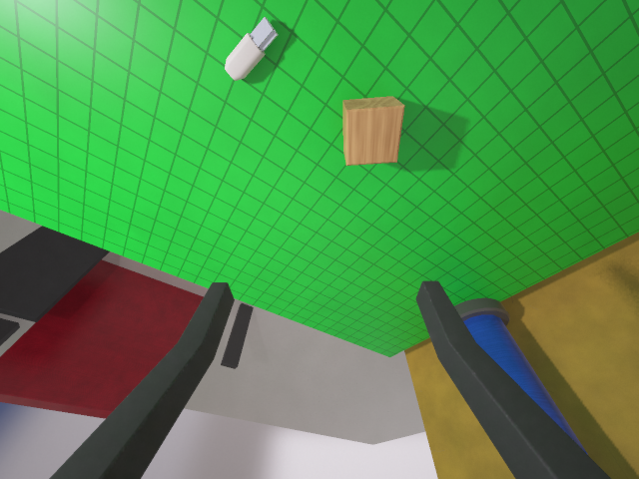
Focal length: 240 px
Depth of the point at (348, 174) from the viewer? 23.7 cm.
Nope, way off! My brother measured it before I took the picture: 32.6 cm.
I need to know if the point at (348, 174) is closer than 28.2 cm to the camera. No.
